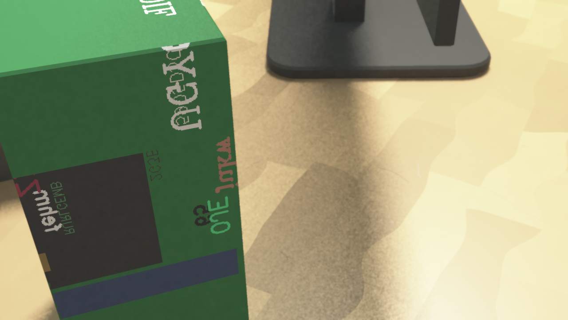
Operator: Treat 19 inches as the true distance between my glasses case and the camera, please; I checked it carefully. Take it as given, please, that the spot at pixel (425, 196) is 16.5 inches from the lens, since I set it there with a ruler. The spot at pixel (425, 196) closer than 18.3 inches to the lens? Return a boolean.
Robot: True
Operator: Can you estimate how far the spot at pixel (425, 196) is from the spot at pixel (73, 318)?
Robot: 9.9 inches.
